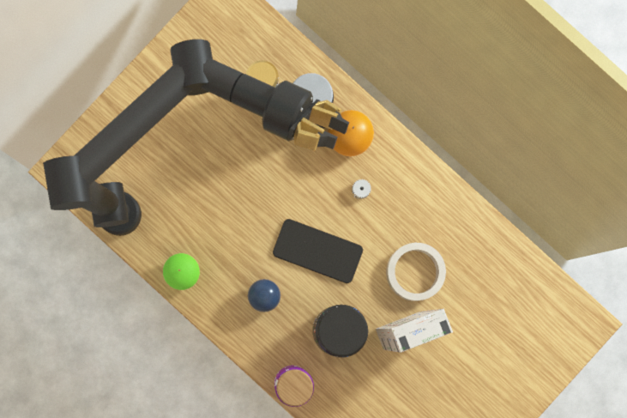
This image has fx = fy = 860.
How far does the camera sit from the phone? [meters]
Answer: 1.48 metres
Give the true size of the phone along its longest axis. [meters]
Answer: 0.15 metres
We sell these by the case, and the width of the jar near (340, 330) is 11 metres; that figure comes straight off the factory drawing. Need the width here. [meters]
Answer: About 0.09 metres, going by the photo. Is 11 metres a typo?
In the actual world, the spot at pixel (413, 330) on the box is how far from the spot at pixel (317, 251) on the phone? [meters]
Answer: 0.26 metres
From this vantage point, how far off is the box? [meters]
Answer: 1.3 metres
